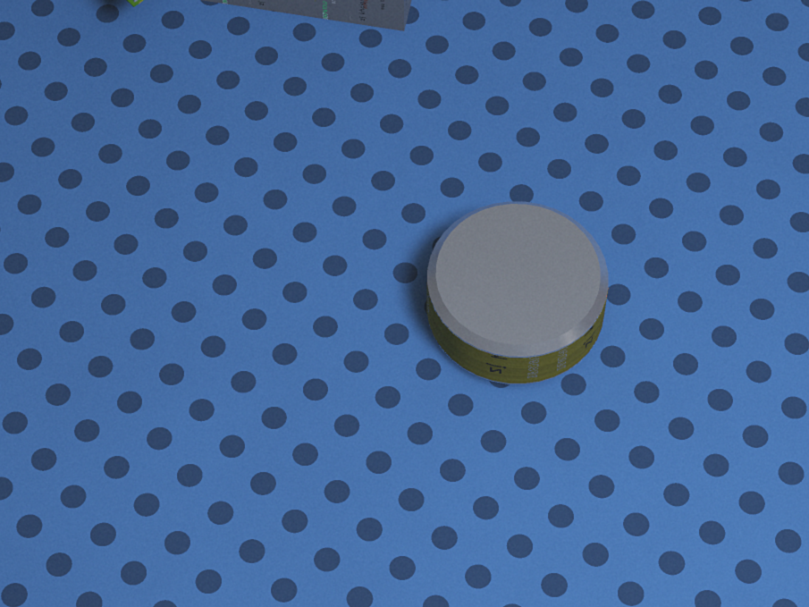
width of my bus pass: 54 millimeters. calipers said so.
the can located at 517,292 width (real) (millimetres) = 83
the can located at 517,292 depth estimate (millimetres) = 1106
